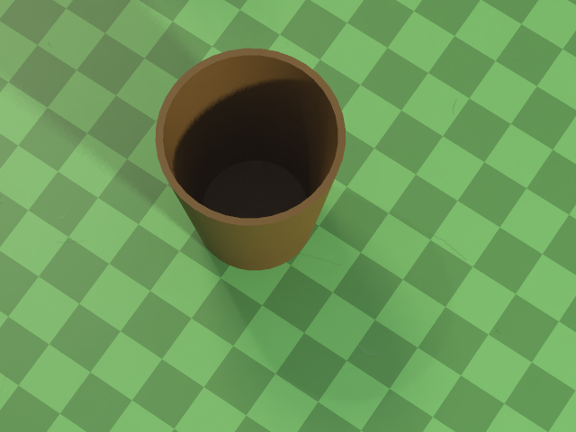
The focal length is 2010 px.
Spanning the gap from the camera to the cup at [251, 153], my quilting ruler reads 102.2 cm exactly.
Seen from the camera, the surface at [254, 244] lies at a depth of 94.9 cm.
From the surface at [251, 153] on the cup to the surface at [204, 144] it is 3.9 cm.
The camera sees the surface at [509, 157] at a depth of 103.4 cm.
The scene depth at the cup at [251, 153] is 102.2 cm.
